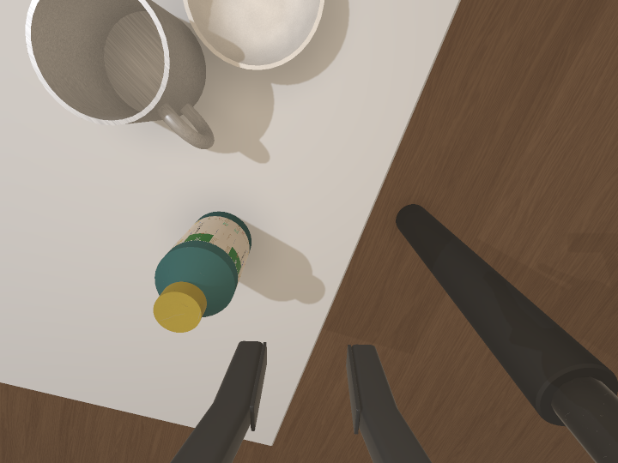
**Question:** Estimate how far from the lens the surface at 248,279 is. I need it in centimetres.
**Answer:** 35.1 cm

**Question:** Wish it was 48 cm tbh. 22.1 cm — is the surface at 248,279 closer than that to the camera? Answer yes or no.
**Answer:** no

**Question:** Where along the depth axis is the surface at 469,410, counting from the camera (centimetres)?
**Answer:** 122.7 cm

